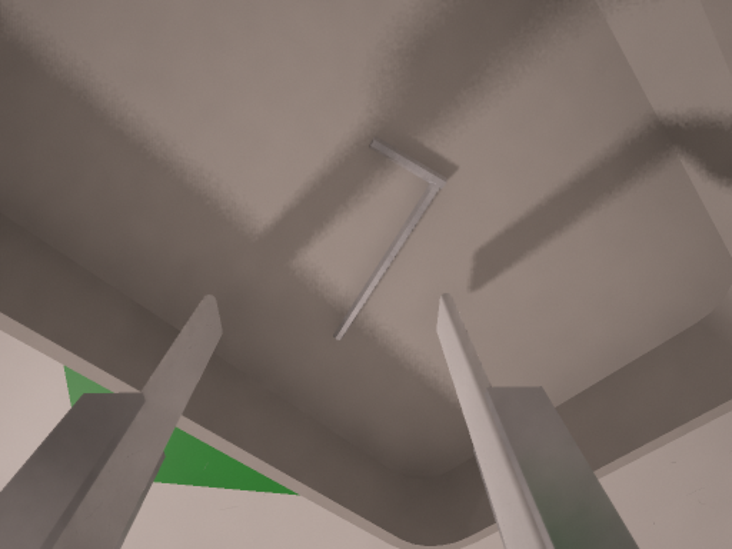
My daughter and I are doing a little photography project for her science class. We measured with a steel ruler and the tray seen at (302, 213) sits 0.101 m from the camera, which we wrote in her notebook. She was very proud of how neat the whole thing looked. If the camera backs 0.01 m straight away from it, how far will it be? 0.111 m
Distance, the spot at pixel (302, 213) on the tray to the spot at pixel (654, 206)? 0.096 m
